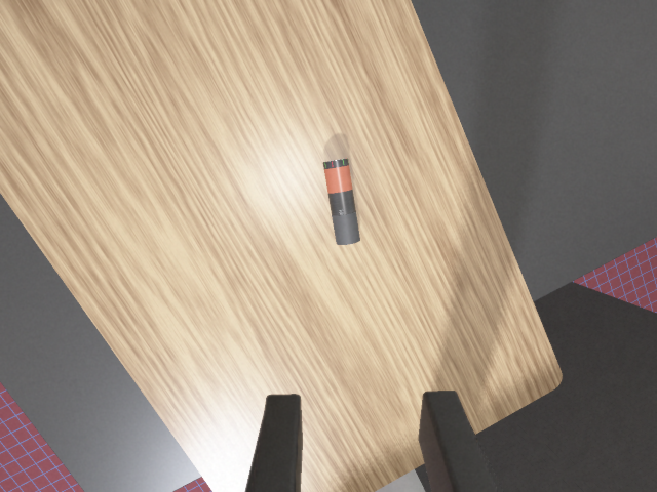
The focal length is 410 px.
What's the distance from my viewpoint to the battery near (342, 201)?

33.7 centimeters from the camera.

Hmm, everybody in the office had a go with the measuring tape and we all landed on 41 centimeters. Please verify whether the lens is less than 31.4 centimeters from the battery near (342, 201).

nope

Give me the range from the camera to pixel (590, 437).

That's 75.7 centimeters.

